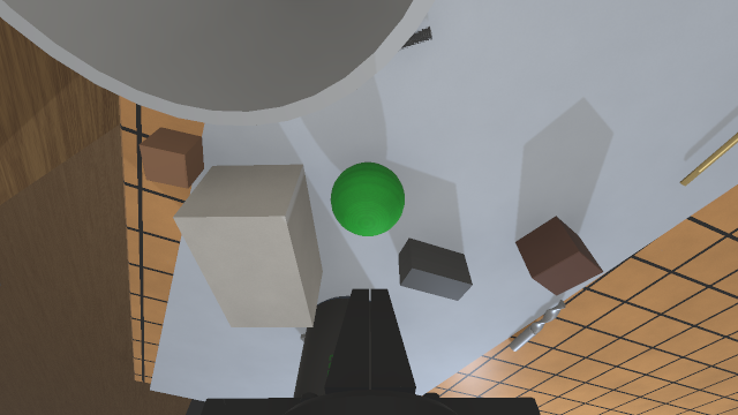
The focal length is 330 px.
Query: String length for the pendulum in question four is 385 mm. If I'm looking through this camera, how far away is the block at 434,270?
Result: Close to 219 mm.
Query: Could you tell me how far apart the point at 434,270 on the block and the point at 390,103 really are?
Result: It's about 112 mm.
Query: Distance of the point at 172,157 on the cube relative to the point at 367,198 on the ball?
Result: I'd say 105 mm.
